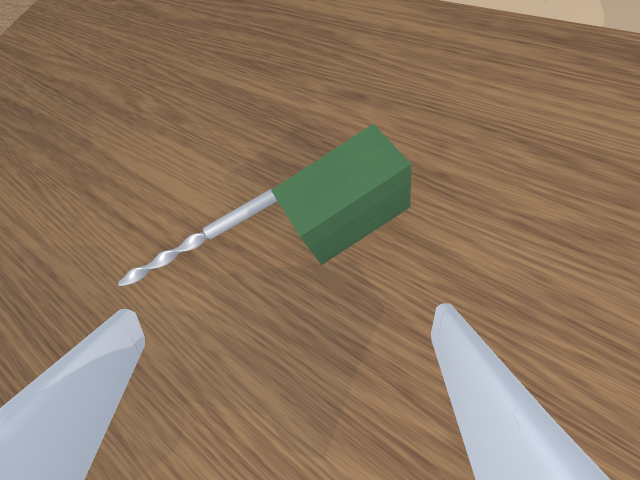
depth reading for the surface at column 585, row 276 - 11.3 cm
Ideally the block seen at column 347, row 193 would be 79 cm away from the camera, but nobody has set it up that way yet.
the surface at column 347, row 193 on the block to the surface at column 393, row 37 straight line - 11.7 cm
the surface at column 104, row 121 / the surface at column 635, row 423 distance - 28.3 cm
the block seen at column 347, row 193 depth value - 11.1 cm
